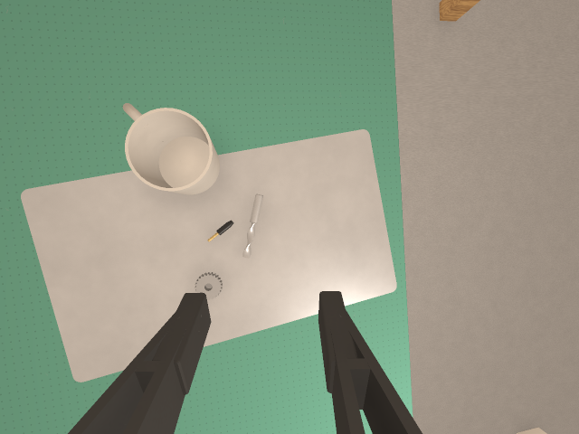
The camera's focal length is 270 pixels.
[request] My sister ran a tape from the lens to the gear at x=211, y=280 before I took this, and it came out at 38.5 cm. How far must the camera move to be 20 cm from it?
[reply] 18.5 cm
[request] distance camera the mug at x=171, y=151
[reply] 37.5 cm
